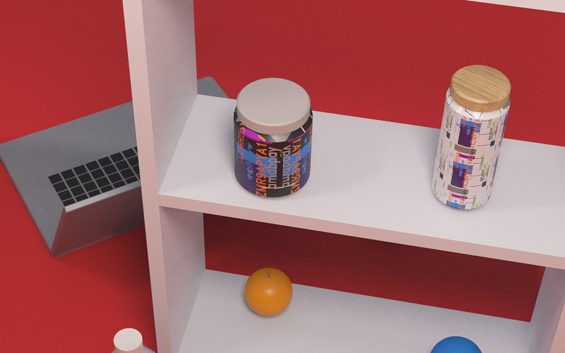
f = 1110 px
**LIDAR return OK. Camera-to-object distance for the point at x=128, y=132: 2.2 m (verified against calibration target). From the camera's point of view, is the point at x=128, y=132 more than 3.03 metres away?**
No.

